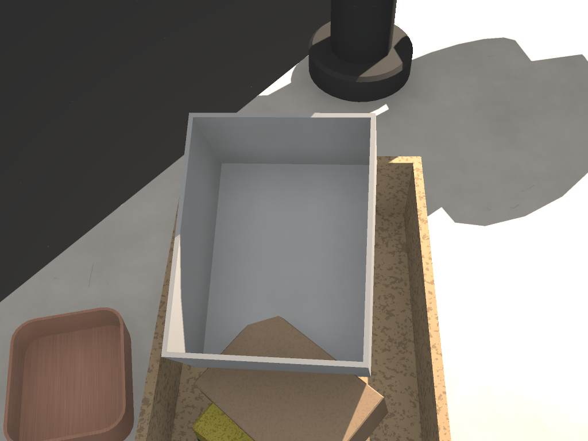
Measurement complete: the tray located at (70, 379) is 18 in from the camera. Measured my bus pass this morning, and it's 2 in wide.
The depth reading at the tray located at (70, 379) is 18 in.
